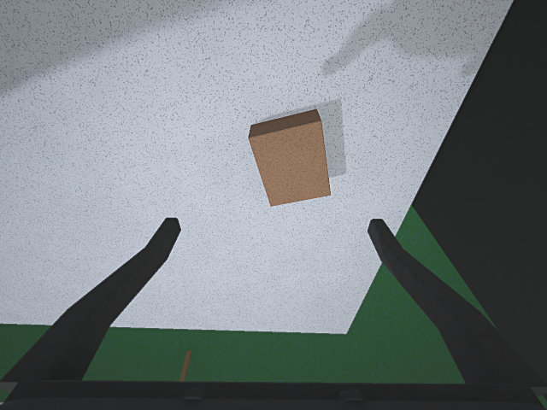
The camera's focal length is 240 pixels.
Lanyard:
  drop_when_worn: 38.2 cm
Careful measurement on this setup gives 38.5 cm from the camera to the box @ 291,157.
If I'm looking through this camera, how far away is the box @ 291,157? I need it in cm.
38.5
